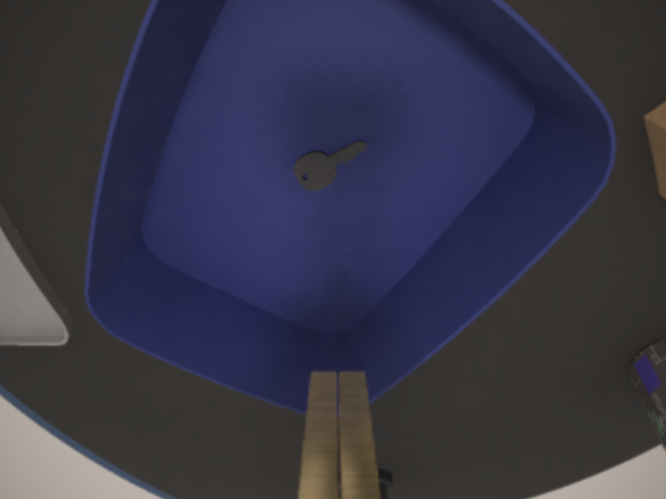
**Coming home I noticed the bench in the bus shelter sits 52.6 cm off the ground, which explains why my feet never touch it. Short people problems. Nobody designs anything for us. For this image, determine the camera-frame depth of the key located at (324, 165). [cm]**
20.1 cm

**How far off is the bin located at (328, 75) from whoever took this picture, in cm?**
17.5 cm

